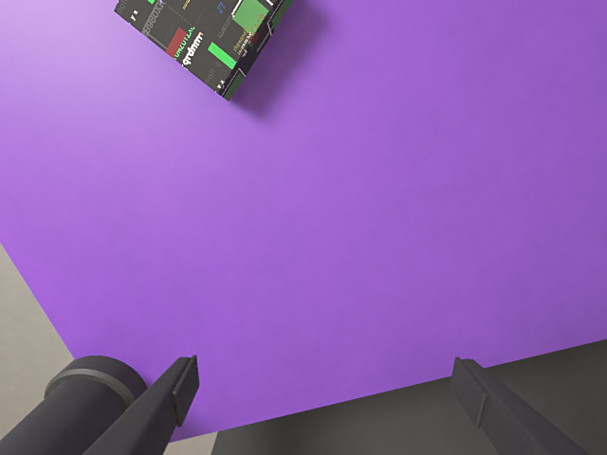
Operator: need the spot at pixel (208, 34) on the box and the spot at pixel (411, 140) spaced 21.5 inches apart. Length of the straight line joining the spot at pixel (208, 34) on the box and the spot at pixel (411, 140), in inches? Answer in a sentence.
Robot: From the spot at pixel (208, 34) on the box to the spot at pixel (411, 140) it is 6.2 inches.
